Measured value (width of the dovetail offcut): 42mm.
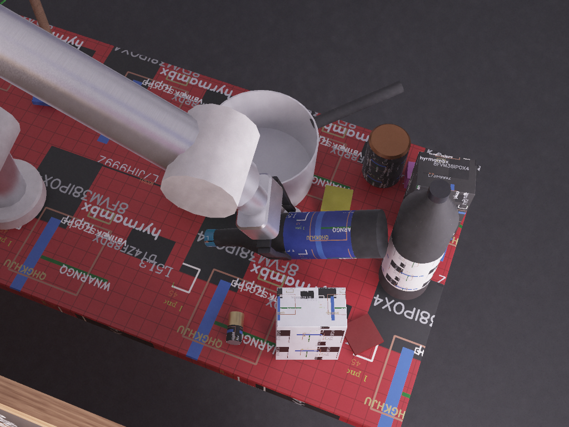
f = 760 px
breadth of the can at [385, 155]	71mm
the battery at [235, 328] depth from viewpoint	1241mm
